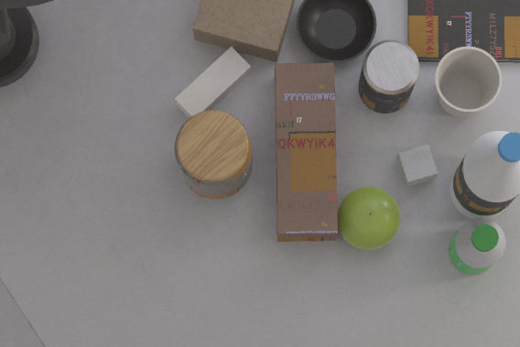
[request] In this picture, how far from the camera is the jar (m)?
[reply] Roughly 2.04 metres.
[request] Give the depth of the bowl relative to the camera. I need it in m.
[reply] Roughly 2.2 metres.
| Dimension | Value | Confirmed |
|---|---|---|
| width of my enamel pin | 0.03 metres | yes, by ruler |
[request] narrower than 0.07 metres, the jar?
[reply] No.
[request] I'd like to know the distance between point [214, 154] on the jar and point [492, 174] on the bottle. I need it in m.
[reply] Roughly 0.32 metres.
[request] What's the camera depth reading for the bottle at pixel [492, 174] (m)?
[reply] Roughly 1.94 metres.
